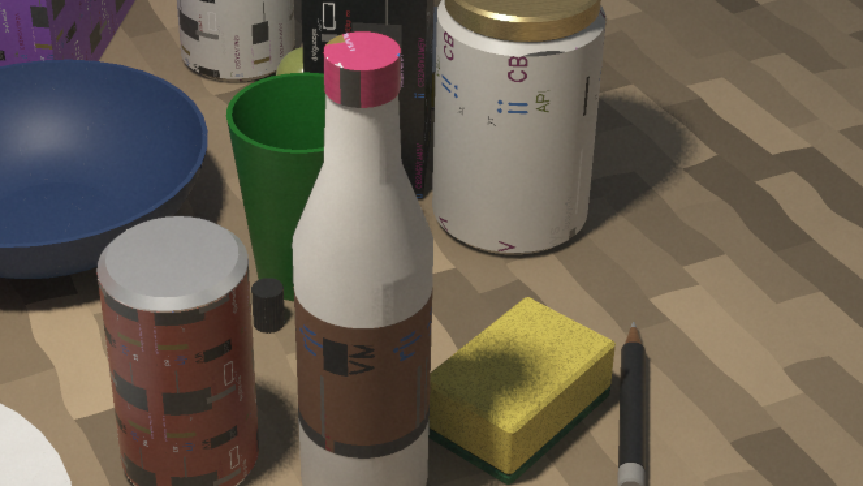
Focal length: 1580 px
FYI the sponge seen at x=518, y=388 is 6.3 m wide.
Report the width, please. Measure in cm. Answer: I think there's been a mix-up: it looks like 6.3 centimeters, not 6.3 m.
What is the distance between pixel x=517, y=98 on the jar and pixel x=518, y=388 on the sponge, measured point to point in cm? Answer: That's roughly 16.1 centimeters.
